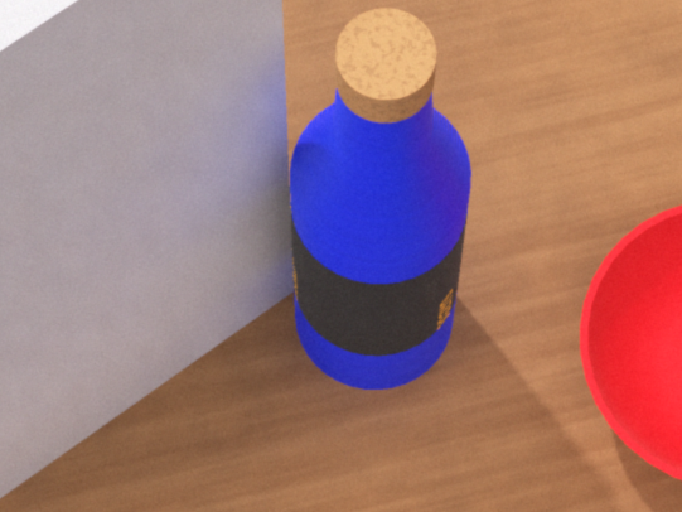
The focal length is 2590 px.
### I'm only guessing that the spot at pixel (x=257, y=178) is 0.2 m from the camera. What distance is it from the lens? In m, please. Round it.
0.86

